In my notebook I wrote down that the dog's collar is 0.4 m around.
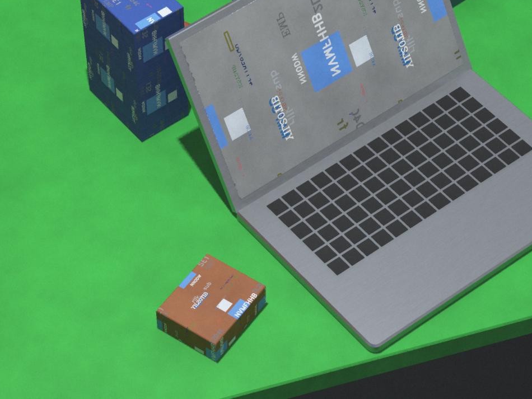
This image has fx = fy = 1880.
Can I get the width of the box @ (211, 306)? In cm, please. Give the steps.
Depth ~ 180.8 cm
Opposite edges: (182, 281), (241, 331)
Size in pixels = sqrt((241 - 182)**2 + (331 - 281)**2) = 77 px
True size = depth * size in pixels / focal length = 180.8 * 77 / 1880 = 7.4 cm
